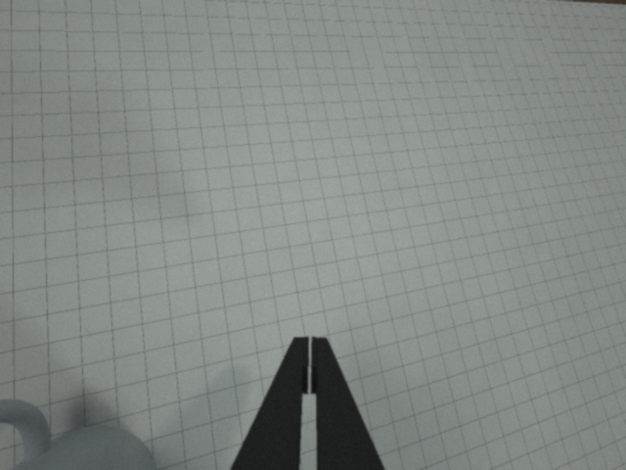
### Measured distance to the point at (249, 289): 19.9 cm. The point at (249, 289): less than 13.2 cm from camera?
No

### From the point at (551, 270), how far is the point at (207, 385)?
The segment joining the point at (551, 270) and the point at (207, 385) has a length of 32.2 cm.

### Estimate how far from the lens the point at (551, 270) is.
Along the camera's viewing axis, the point at (551, 270) is 25.6 cm out.

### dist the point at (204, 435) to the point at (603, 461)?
The vector from the point at (204, 435) to the point at (603, 461) has a length of 33.4 cm.

